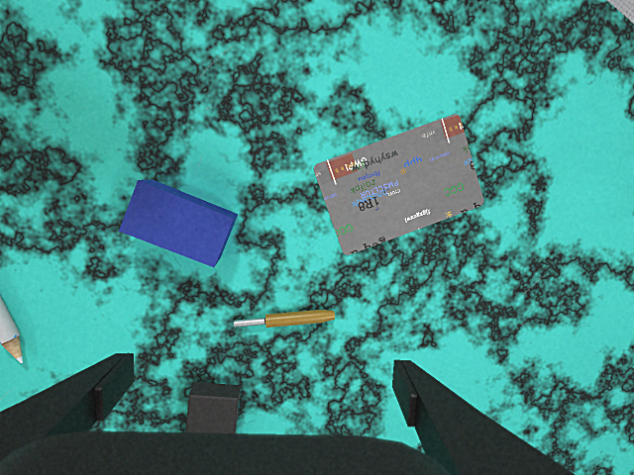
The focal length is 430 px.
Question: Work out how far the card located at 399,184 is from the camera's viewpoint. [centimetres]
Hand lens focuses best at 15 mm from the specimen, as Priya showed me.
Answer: 23.8 cm

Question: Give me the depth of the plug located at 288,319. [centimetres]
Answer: 23.7 cm

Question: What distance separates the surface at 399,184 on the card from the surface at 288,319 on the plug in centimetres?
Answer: 9.7 cm

